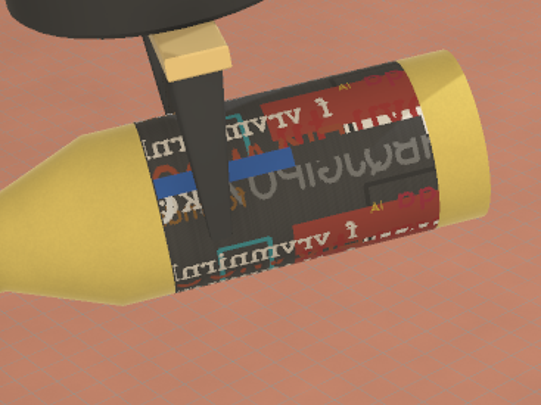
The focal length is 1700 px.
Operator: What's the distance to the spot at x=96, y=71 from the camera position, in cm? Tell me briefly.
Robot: Roughly 90.4 centimeters.
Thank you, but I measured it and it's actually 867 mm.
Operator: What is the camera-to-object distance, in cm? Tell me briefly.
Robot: 86.7 centimeters, going by the figure you gave.
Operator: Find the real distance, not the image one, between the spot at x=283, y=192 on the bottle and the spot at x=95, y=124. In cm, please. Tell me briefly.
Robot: I get 37.6 centimeters.
